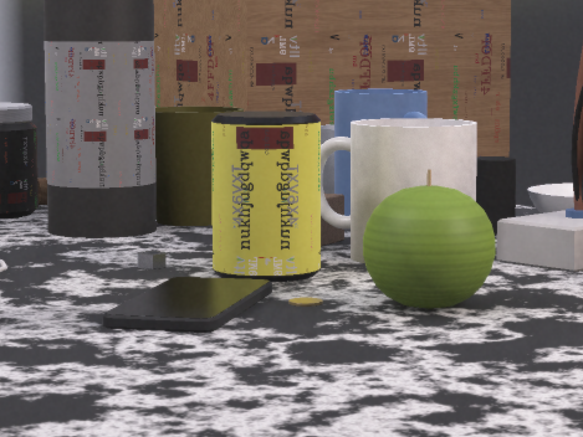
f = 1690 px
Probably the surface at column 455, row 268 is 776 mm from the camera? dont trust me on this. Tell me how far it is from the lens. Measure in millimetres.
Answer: 989 mm
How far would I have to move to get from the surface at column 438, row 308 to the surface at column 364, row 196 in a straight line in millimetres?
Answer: 190 mm
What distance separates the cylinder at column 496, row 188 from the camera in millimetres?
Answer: 1338 mm
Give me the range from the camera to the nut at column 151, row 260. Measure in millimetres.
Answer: 1177 mm
